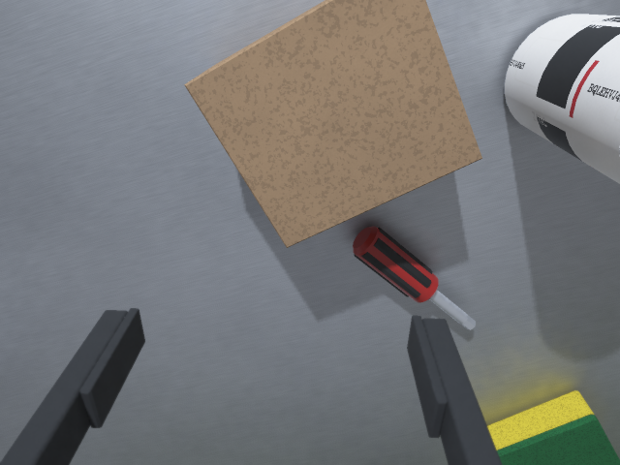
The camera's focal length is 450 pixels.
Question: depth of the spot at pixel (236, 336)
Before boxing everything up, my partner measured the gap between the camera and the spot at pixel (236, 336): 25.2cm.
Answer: 25.2cm

